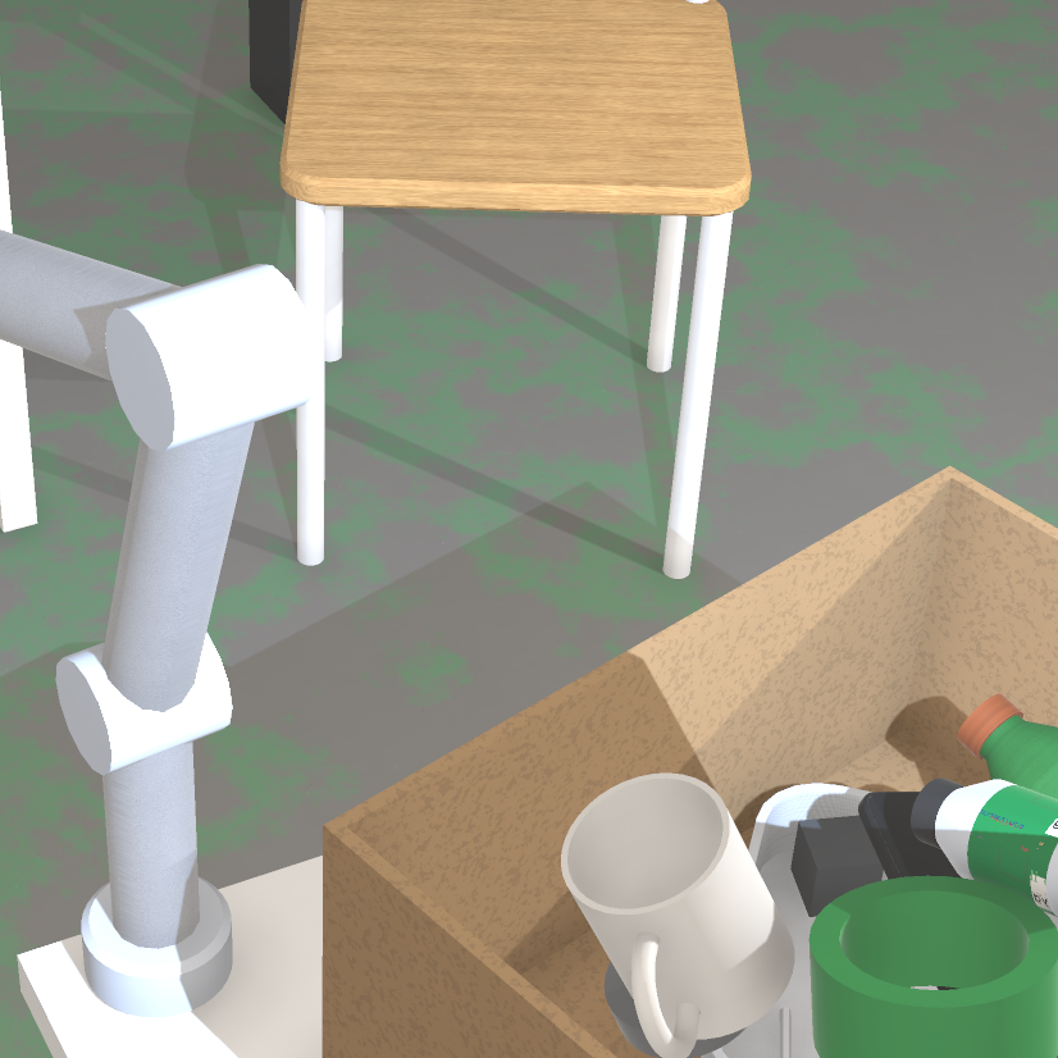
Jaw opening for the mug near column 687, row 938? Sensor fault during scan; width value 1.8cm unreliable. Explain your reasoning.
Depth ~ 106.4 cm
Edges: (603, 946), (755, 867)
Span in the image = sqrt((755 - 603)**2 + (946 - 867)**2) = 171 px
Focal length ~ 2520 px
Real span = depth * span in the image / focal length = 106.4 * 171 / 2520 = 7.2 cm
